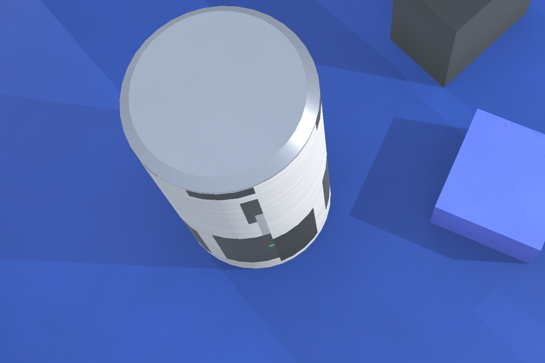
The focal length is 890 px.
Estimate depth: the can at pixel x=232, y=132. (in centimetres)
28.1
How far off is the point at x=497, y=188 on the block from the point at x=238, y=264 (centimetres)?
11.4
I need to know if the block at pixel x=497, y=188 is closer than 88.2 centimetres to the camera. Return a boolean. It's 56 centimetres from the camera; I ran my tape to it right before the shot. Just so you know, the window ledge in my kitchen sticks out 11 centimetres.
true
